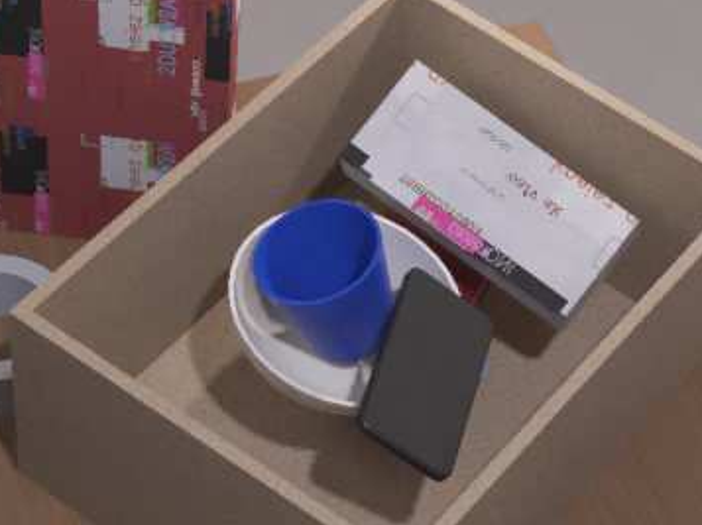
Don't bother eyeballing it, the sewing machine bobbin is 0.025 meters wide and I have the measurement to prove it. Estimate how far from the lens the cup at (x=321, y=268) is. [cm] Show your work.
Physical size ~ 9.8 cm
Opposite edges: (285, 215), (384, 329)
Size in pixels = sqrt((384 - 285)**2 + (329 - 215)**2) = 151 px
Focal length ~ 2490 px
Distance from the camera = focal length * physical size / size in pixels = 2490 * 9.8 / 151 = 161.6 cm
